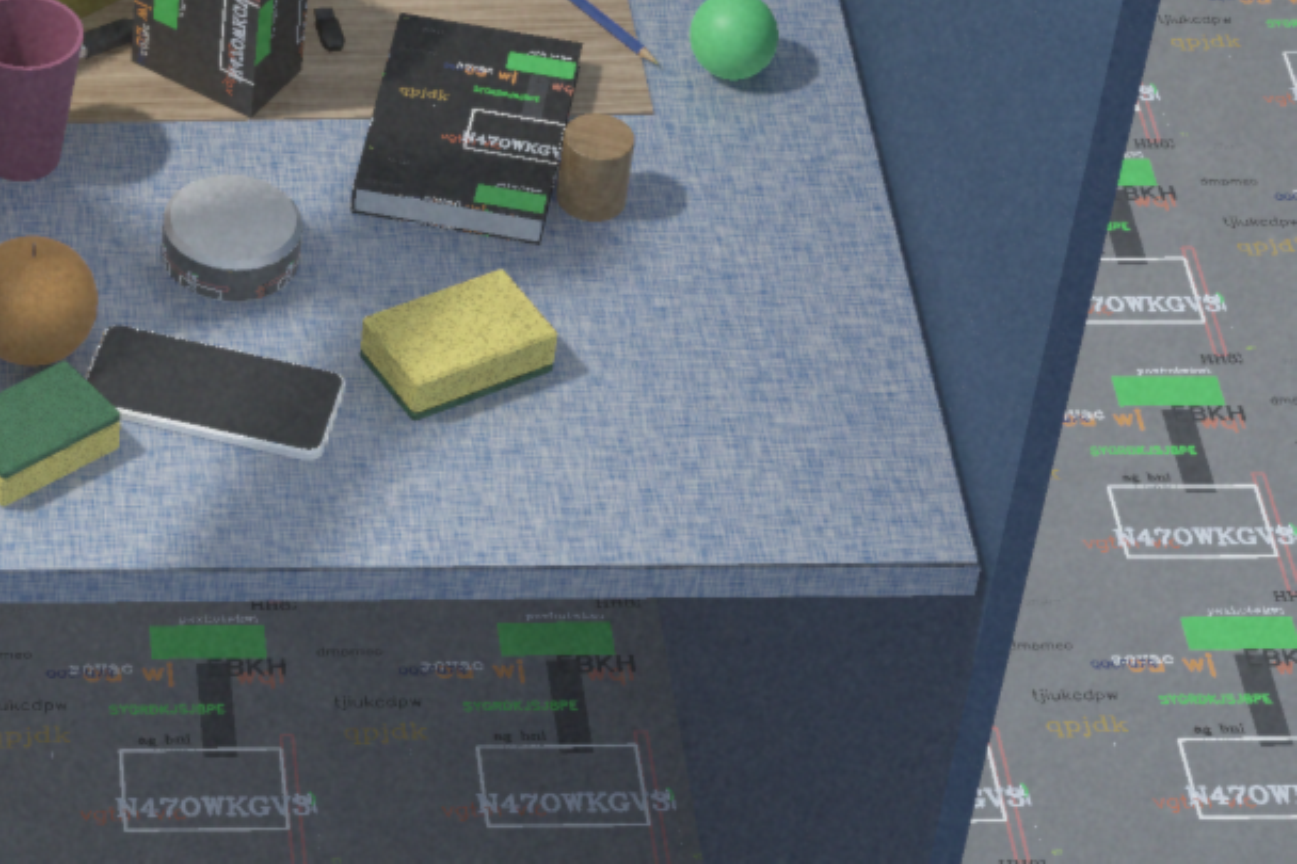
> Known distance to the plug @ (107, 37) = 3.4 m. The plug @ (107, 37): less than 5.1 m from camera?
yes
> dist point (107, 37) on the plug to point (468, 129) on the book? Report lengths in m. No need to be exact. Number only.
0.3
